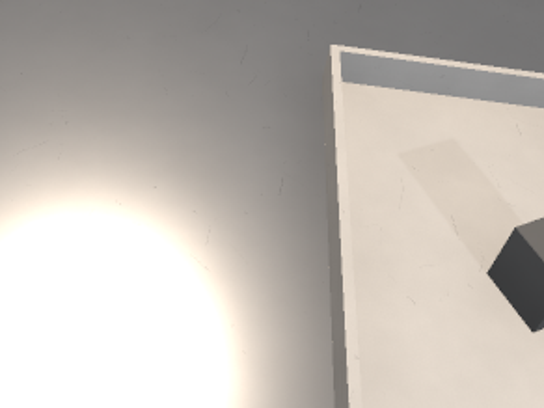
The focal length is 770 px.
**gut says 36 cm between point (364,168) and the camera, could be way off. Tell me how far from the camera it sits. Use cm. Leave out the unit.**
40.4

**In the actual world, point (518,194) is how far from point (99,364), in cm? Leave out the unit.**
23.5

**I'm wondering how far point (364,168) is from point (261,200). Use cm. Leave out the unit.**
6

